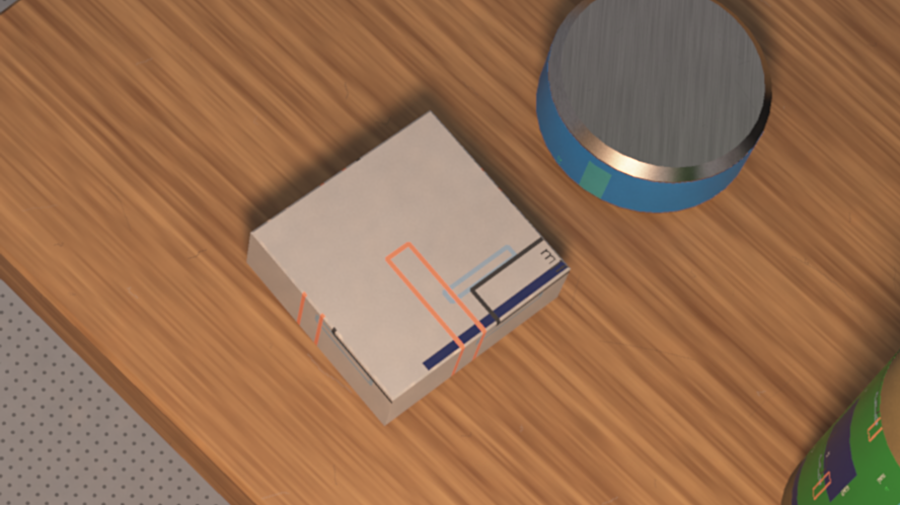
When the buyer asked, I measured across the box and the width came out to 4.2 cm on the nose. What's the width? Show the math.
True size = 4.2 cm (your figure)
No estimate is needed, so the answer is 4.2 cm.
